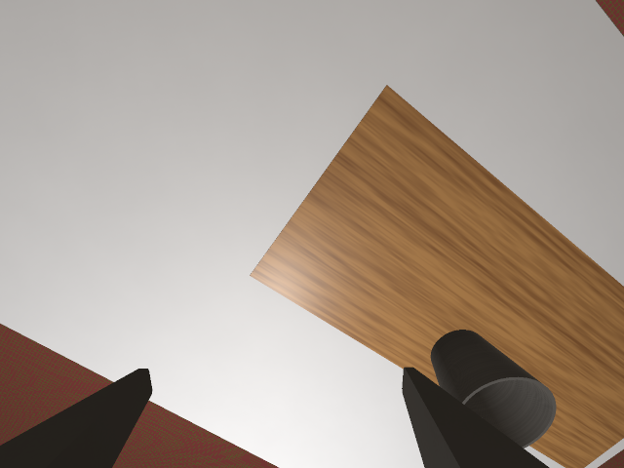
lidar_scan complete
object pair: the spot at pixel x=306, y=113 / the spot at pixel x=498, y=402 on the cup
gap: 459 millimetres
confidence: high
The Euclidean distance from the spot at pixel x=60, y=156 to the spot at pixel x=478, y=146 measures 499 millimetres.
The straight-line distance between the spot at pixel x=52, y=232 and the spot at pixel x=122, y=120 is 175 millimetres.
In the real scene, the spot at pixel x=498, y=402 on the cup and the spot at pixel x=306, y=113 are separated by 459 millimetres, point to point.
